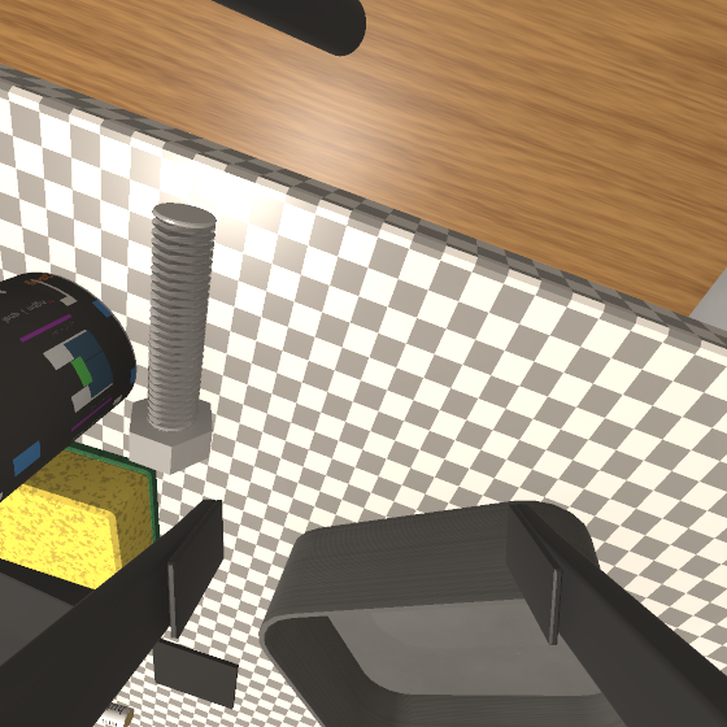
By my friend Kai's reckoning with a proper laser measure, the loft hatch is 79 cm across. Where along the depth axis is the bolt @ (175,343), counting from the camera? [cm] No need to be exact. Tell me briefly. Estimated at 16 cm.
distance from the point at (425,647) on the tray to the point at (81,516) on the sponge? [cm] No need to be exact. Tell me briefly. I get 19 cm.
